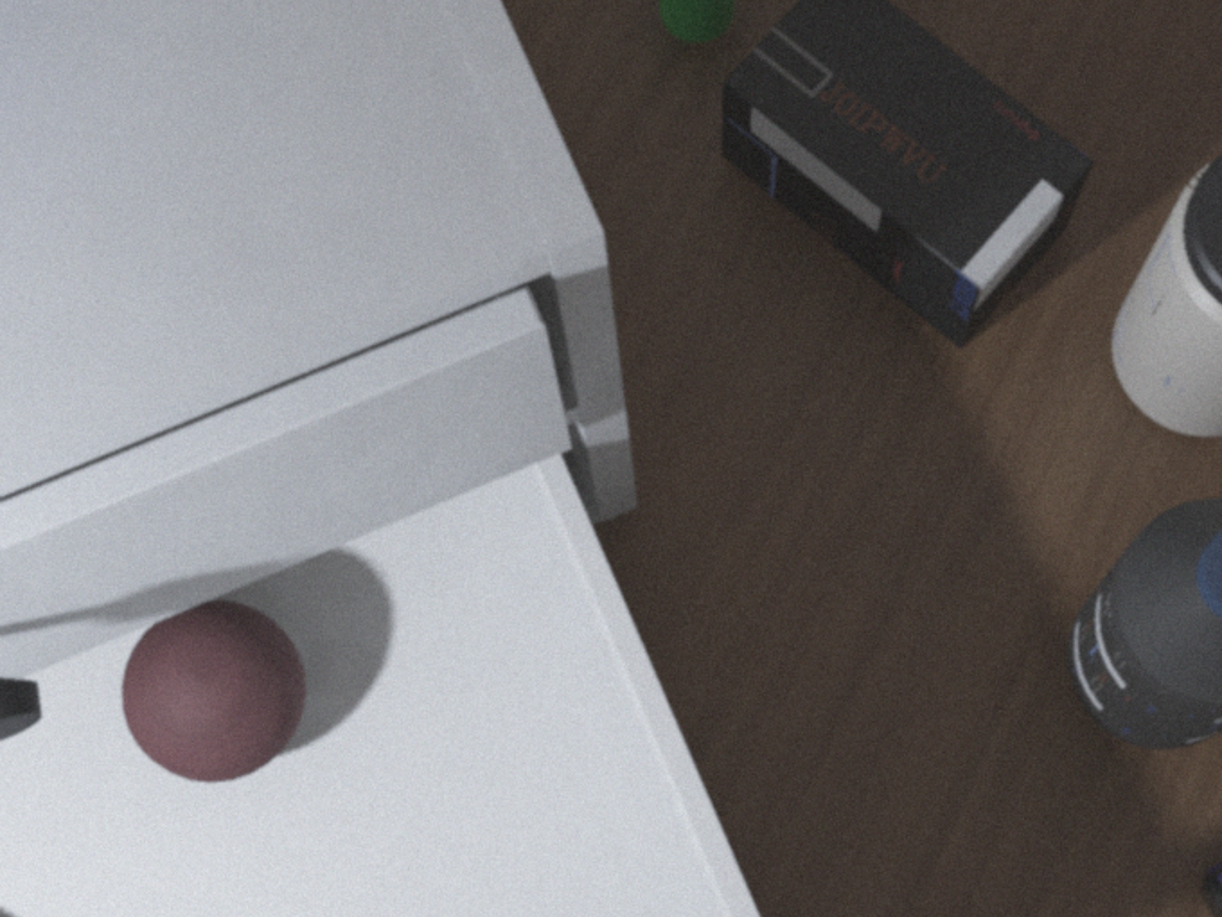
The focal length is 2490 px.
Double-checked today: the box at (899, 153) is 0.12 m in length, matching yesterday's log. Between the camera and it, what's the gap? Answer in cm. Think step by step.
Real span ~ 12.0 cm, as given
Endpoints: (762, 40), (1035, 262)
Span in pixels = sqrt((1035 - 762)**2 + (262 - 40)**2) = 352 px
Distance = focal length * real span / span in pixels = 2490 * 12.0 / 352 = 84.9 cm
